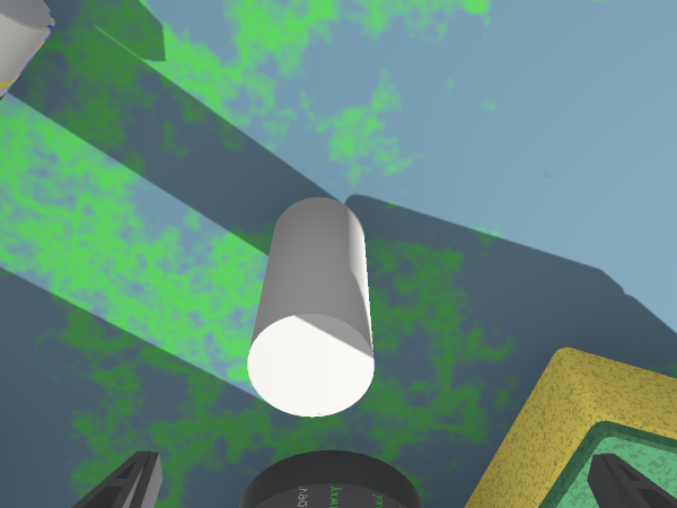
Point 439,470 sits 231mm from the camera.
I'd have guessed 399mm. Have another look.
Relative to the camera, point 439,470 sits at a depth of 231mm.
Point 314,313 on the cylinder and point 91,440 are 133mm apart.
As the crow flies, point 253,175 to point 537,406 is 112mm.
